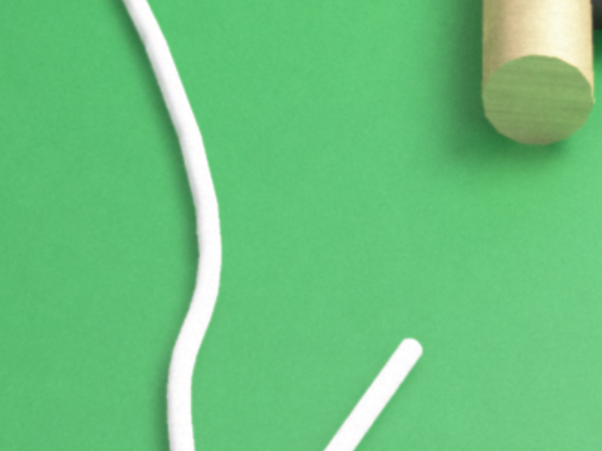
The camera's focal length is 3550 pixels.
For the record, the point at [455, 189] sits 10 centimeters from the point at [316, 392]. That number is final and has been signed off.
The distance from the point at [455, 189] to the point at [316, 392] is 10 centimeters.
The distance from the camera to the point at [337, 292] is 97 centimeters.
